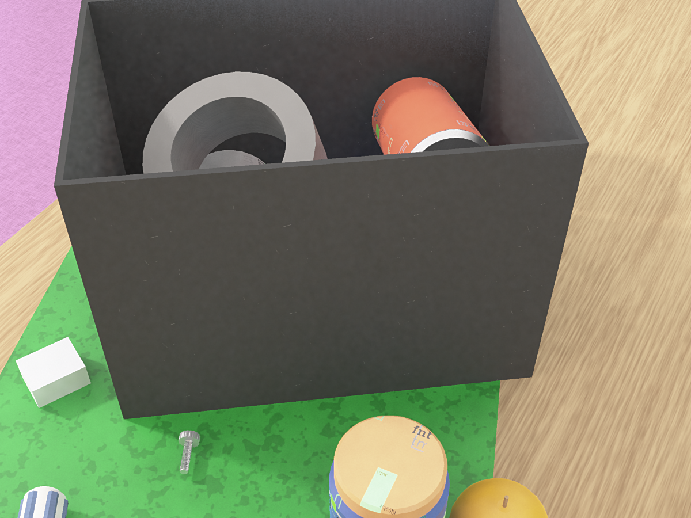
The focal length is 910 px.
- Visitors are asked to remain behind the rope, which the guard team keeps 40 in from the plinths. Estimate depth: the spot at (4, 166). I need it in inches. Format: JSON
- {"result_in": 71}
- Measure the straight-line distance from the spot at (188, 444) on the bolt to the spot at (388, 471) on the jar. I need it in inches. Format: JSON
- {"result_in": 7.1}
